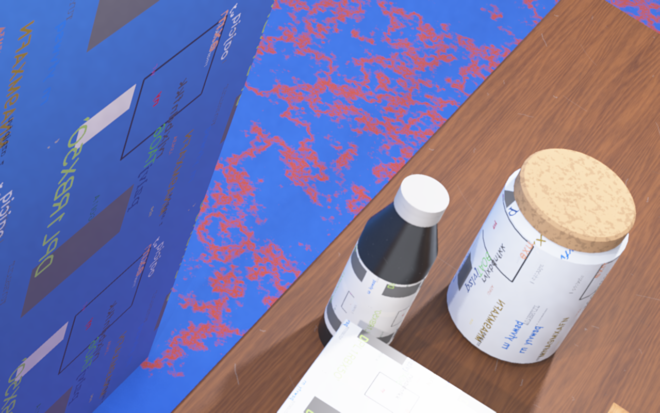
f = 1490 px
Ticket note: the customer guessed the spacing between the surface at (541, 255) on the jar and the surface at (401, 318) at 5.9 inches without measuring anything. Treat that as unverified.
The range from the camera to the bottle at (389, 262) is 35 inches.
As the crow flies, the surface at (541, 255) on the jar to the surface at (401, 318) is 3.8 inches.
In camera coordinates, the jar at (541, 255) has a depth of 36.3 inches.
